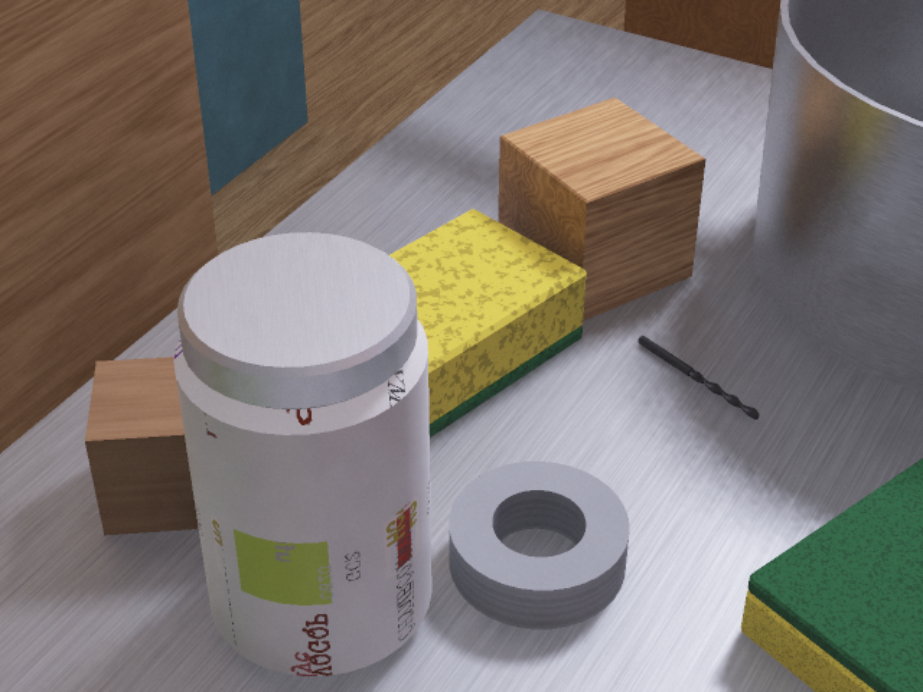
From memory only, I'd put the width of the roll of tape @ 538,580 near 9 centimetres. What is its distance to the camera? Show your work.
Physical size ≈ 5.9 cm
Edges: (450, 545), (626, 545)
Size in pixels = 626 - 450 = 176 px
Focal length ≈ 1510 px
Distance from the camera = focal length · physical size / size in pixels = 1510 · 5.9 / 176 = 50.6 cm
